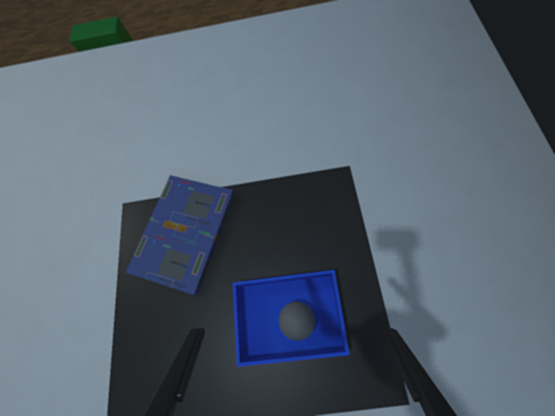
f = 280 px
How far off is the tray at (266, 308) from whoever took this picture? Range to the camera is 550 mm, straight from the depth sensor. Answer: 550 mm
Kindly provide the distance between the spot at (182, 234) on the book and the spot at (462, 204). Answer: 598 mm
